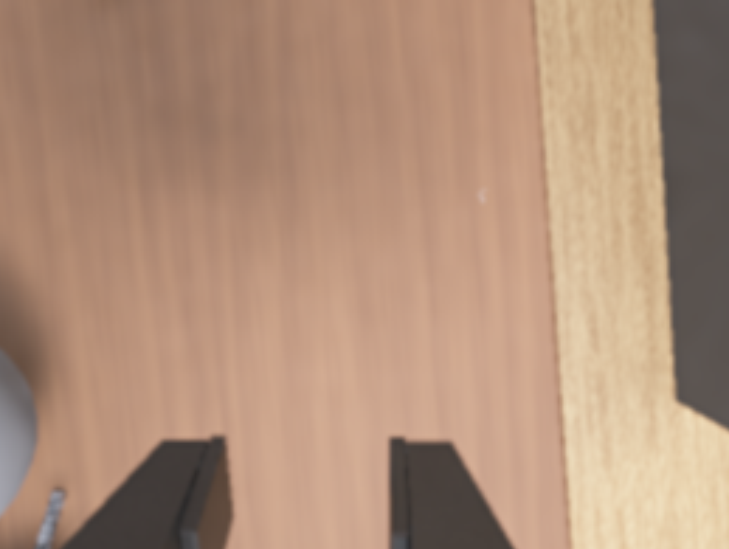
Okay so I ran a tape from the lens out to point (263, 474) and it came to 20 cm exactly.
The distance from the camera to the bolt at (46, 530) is 19 cm.
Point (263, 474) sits 20 cm from the camera.
